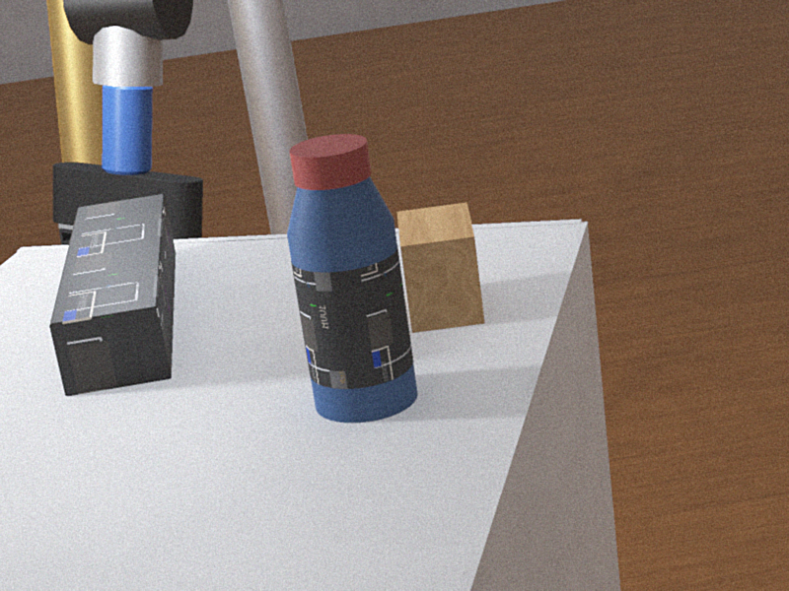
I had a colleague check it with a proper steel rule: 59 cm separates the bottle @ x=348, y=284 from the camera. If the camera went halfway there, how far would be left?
29.5 cm.
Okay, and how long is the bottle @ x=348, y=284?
11.3 cm.
